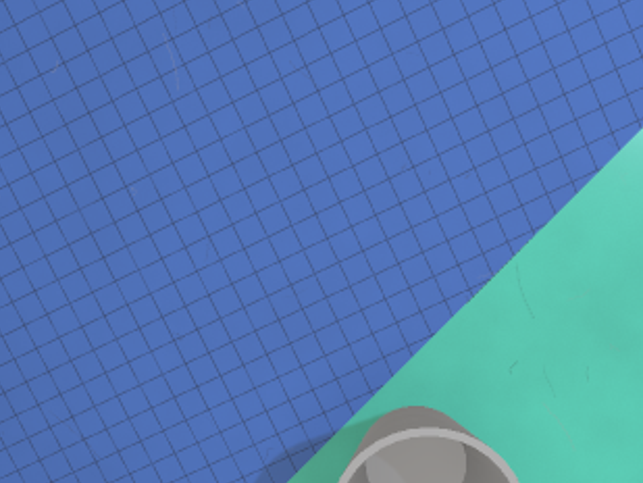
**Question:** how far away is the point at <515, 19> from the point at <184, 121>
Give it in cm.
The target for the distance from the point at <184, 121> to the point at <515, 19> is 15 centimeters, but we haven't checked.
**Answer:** 14.2 centimeters

